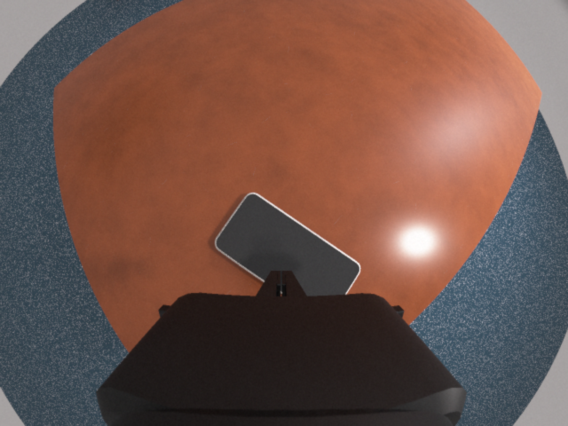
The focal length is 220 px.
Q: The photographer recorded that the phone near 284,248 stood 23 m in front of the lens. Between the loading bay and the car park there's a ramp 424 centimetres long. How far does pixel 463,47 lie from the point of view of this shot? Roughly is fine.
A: Its depth is about 35 centimetres.
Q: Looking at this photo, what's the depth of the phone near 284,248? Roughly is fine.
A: That 23 m doesn't fit this picture. I'd estimate 23 centimetres.
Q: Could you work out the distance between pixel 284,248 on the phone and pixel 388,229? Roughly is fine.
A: Approximately 13 centimetres.
